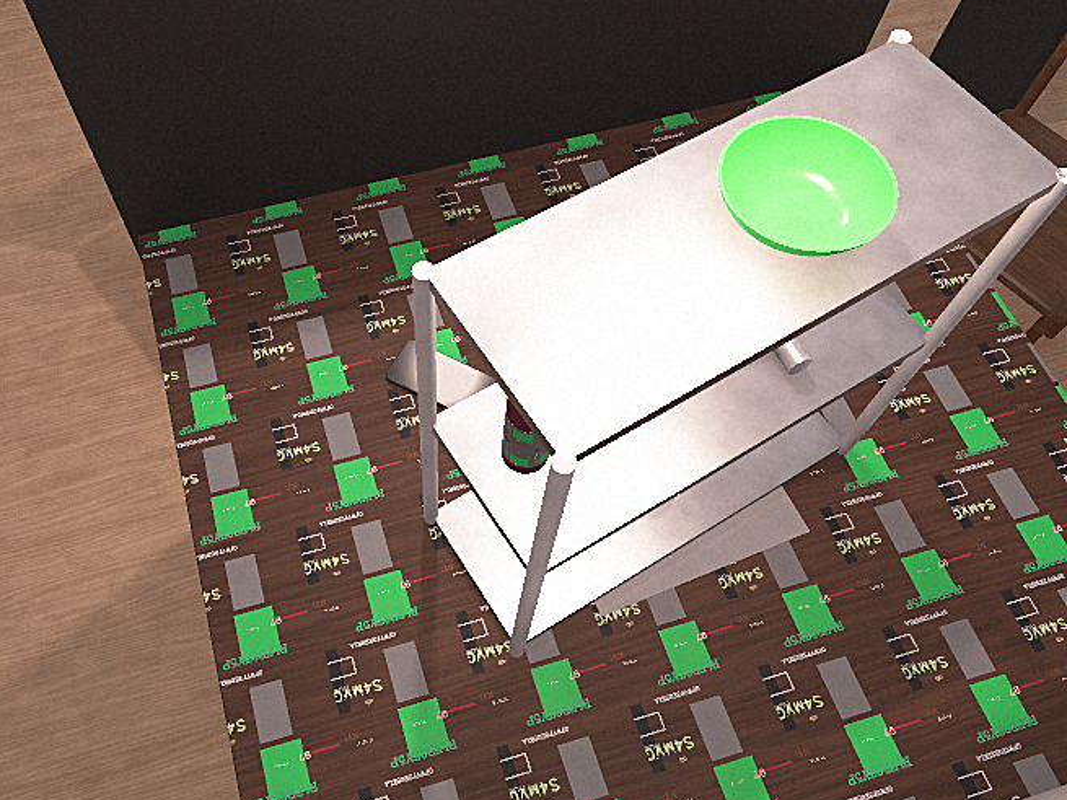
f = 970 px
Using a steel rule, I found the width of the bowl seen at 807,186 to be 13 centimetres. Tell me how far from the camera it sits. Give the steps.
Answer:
Physical span = 13.0 cm, as given
Edges: (720, 186), (896, 186)
Apparent span = 896 − 720 = 176 px
Depth = focal length × physical span ÷ apparent span = 970 × 13.0 ÷ 176 = 71.6 cm
